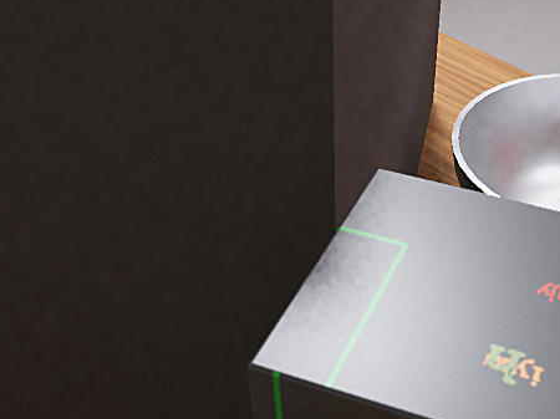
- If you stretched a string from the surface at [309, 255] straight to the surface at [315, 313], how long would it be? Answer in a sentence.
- Measured point to point, the surface at [309, 255] and the surface at [315, 313] are 6.7 centimetres apart.
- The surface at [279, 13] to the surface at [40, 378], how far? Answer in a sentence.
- Measured in 3D, the distance from the surface at [279, 13] to the surface at [40, 378] is 16.3 centimetres.
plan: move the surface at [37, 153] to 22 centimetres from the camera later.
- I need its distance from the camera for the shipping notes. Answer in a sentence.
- The depth of the surface at [37, 153] is 23.7 centimetres.
